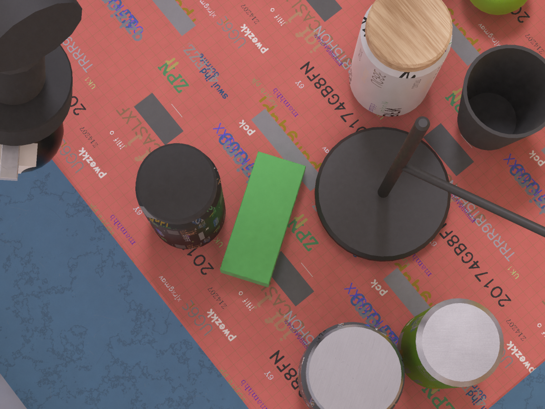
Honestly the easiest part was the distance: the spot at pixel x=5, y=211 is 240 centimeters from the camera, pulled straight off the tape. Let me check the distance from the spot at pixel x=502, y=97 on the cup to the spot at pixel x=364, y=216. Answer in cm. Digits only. 21.4
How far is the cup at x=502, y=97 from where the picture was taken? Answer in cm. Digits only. 123.2
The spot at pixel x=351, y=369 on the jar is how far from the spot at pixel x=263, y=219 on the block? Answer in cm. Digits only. 21.4
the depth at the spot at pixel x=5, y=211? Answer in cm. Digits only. 240
